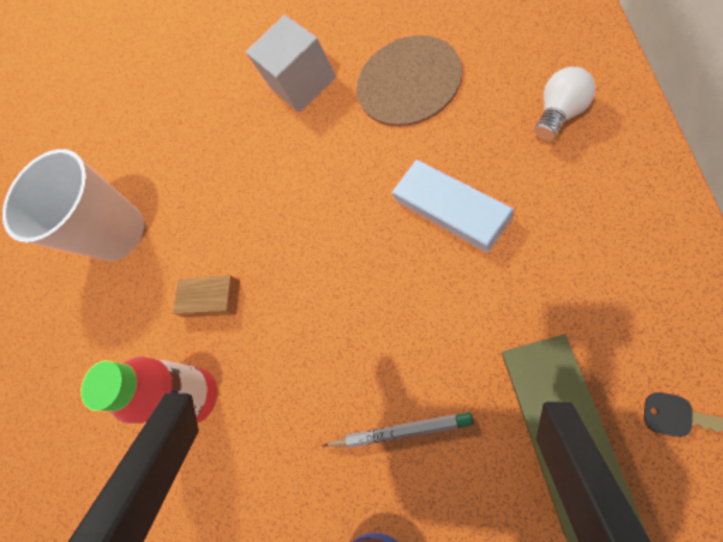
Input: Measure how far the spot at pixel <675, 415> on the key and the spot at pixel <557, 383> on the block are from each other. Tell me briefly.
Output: approx 7.2 cm
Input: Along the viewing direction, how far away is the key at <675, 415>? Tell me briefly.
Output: About 27 cm from the camera.
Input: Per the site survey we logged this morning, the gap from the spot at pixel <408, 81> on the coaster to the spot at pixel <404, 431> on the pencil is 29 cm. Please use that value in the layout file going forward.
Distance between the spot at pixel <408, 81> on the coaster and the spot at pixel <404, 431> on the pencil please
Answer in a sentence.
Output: The answer is 29 cm.
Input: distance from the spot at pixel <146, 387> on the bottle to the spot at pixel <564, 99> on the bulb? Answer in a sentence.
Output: I get 34.7 cm.
